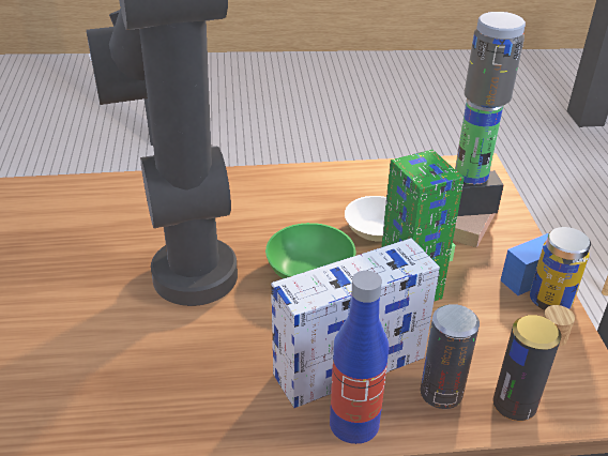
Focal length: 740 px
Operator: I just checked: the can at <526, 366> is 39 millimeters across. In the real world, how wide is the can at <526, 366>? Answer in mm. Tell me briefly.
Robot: 39 millimeters, going by the figure you gave.
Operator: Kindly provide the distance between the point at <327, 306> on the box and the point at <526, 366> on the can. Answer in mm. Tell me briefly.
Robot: Straight line: 179 millimeters.
